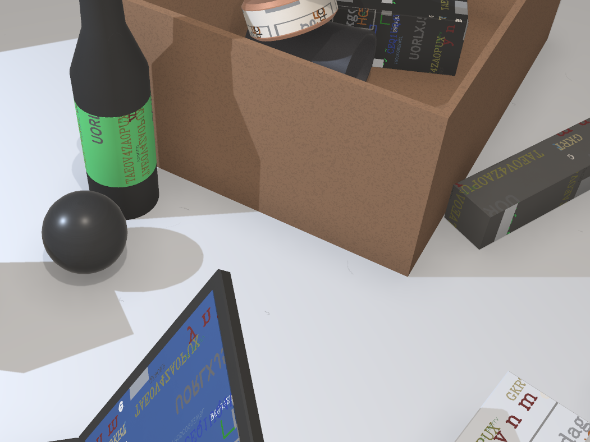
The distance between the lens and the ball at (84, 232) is 62cm.
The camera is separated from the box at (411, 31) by 84cm.
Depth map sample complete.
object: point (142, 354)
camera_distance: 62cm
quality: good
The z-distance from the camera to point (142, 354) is 62cm.
